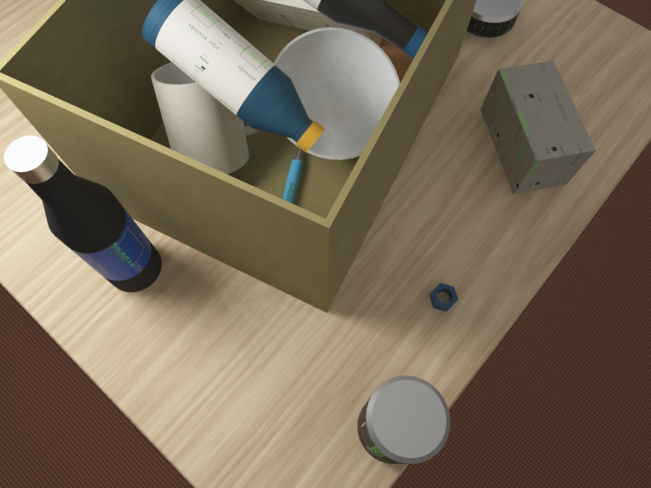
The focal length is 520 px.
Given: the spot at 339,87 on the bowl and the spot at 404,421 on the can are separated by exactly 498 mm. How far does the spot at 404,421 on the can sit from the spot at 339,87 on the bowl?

498 mm.

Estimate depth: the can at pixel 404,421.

About 516 mm.

